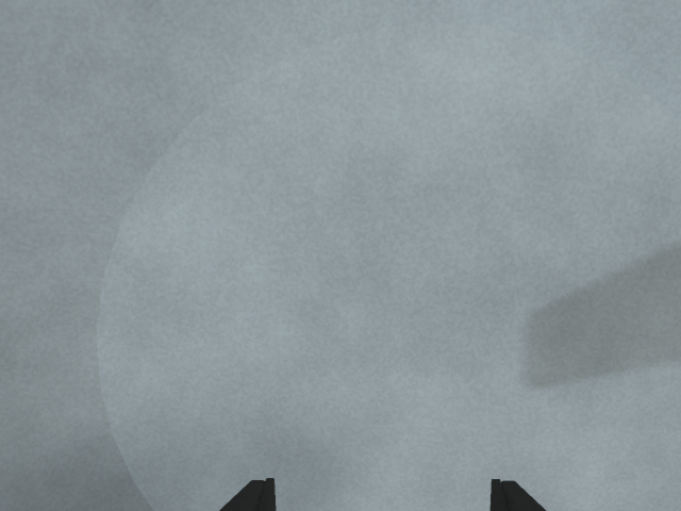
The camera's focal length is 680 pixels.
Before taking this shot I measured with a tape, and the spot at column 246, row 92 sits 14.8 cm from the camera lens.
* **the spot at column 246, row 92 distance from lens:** 14.8 cm
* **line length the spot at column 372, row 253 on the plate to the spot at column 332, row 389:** 3.5 cm
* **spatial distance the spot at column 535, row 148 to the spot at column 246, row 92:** 6.5 cm
